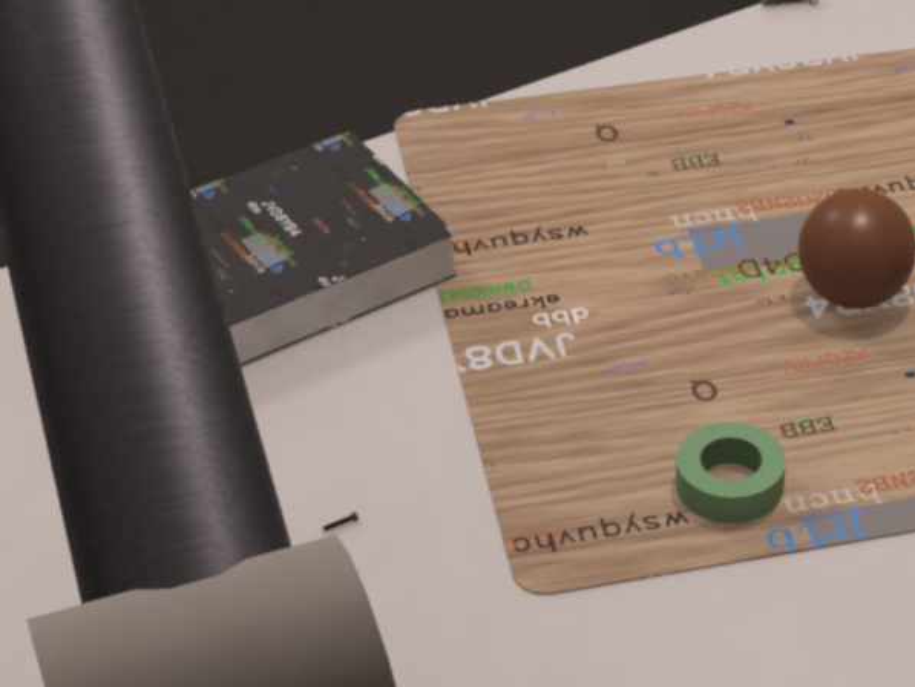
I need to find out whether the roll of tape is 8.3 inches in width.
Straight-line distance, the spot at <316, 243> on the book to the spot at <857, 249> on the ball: 11.8 inches.
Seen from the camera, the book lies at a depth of 47.1 inches.
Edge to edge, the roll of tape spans 2.2 inches.
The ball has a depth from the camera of 46 inches.
